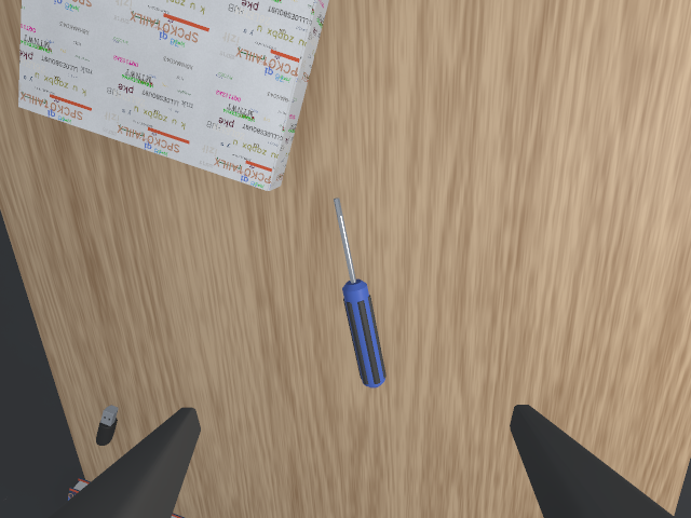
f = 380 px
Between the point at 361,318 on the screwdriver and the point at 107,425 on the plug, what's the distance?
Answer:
21 cm
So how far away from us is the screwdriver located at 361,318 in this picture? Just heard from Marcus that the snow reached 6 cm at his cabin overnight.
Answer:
23 cm
